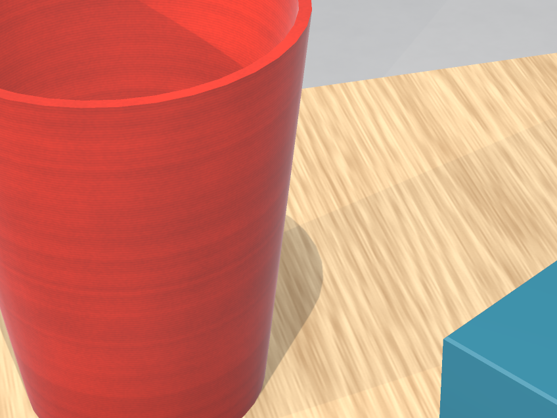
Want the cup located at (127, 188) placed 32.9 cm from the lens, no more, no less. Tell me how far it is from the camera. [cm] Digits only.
34.2

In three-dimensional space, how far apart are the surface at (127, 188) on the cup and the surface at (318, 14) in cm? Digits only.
209

